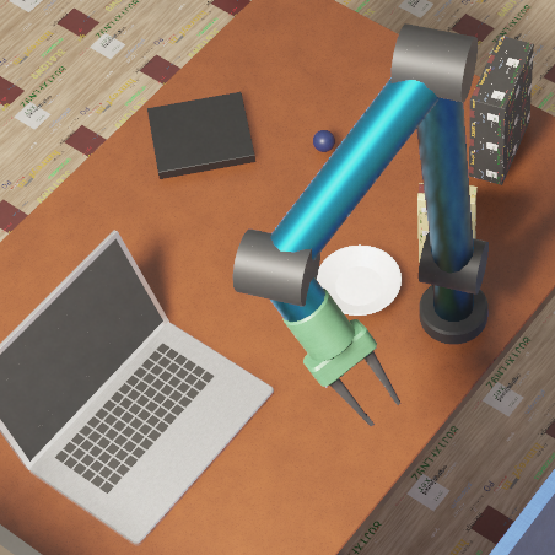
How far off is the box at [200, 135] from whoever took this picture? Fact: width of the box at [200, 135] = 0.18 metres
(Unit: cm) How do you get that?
Physical size = 18.0 cm (your figure)
Opposite edges: (154, 143), (248, 126)
Size in the image = √((248 - 154)² + (143 - 126)²) = 96 px
Focal length ≈ 1790 px
Depth = focal length × physical size / size in the image = 1790 × 18.0 / 96 = 335.6 cm
